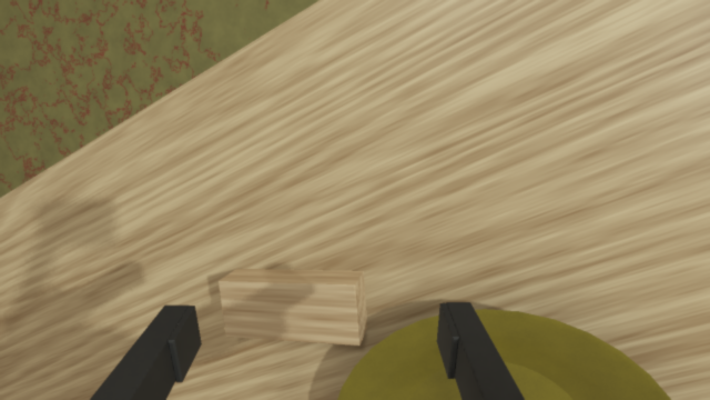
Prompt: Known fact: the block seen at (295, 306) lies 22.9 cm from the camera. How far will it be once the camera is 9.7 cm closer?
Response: 13.2 cm

